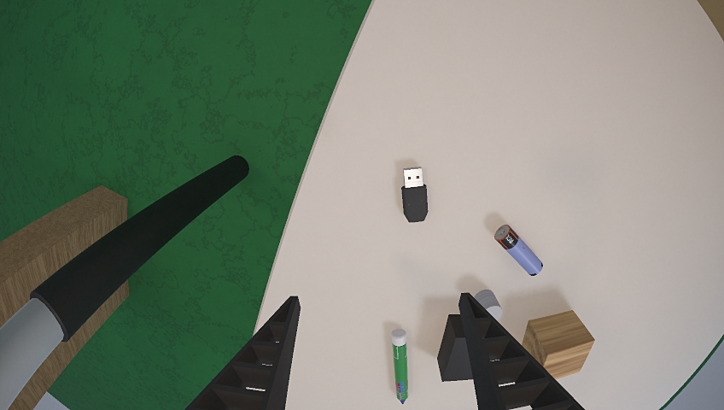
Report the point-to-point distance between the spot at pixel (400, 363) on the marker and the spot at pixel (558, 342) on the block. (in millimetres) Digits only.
141

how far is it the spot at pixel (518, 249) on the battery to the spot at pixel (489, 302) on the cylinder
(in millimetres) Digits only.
47

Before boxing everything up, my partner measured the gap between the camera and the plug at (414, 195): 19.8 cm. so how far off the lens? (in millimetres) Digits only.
198

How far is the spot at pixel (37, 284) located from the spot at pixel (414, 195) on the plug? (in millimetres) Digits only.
1179

